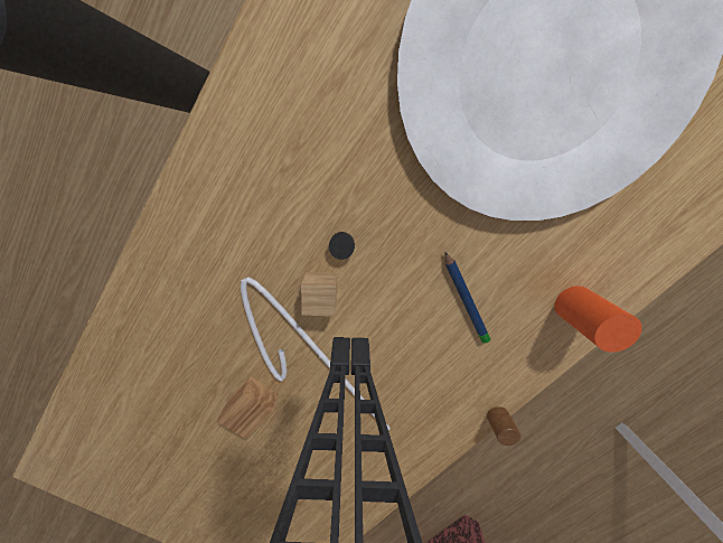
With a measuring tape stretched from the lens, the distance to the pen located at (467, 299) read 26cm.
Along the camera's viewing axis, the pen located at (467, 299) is 26cm out.
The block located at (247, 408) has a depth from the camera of 28cm.
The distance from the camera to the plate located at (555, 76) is 20.7cm.
